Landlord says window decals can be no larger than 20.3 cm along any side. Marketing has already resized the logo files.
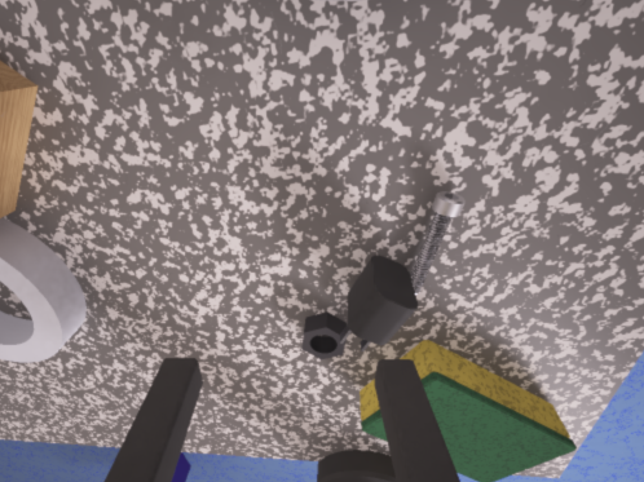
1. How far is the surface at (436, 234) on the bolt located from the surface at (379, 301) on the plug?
4.2 cm
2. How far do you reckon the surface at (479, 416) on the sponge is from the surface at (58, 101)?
27.6 cm
